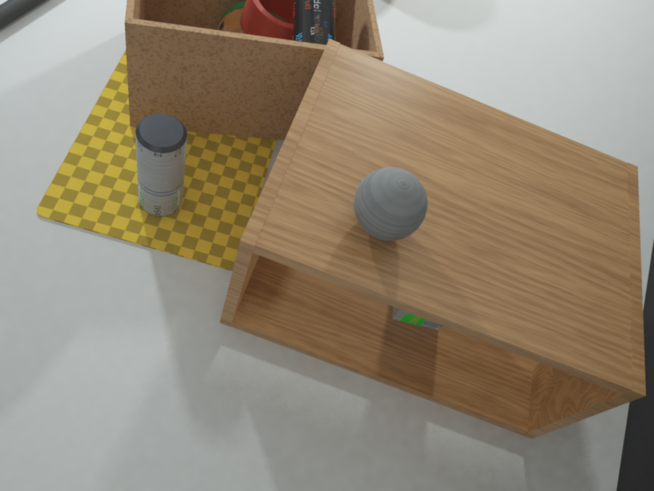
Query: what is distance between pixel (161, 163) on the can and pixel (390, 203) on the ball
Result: 26.9 cm.
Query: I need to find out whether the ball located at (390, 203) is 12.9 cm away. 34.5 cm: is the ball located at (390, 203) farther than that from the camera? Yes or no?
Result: Yes.
